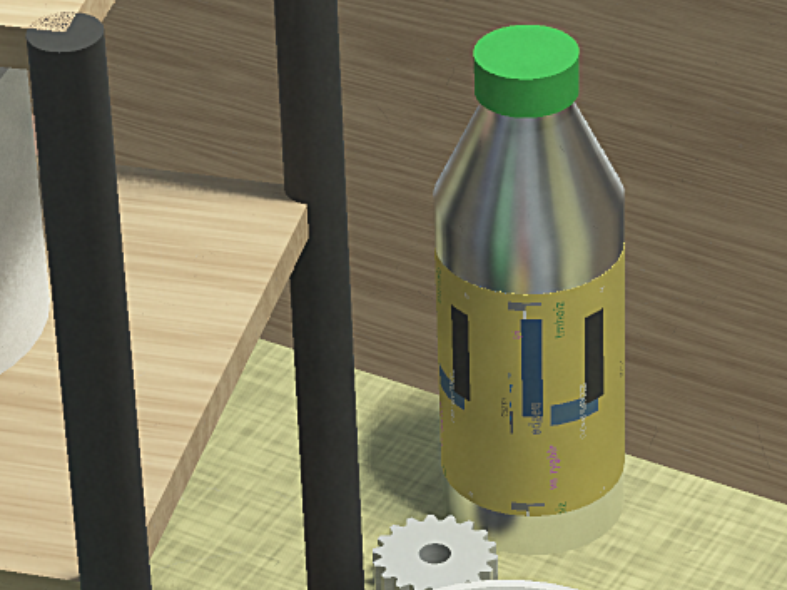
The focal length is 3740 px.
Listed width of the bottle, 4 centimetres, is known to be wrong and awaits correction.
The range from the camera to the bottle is 108.3 centimetres.
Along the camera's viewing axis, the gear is 112.2 centimetres out.
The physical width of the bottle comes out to 5.4 centimetres.
